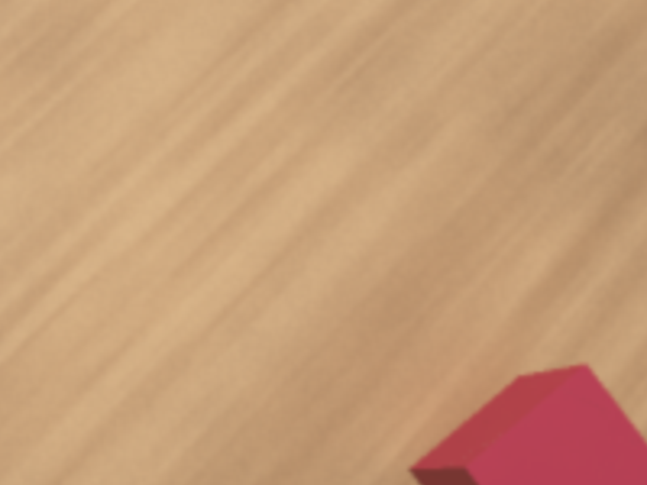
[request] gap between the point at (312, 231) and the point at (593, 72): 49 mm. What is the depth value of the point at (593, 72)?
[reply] The point at (593, 72) is at a depth of 208 mm.
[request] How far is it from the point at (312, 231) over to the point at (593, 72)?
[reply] The vector from the point at (312, 231) to the point at (593, 72) has a length of 49 mm.
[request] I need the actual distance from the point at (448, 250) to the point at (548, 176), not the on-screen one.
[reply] Going straight from the point at (448, 250) to the point at (548, 176) covers 19 mm.
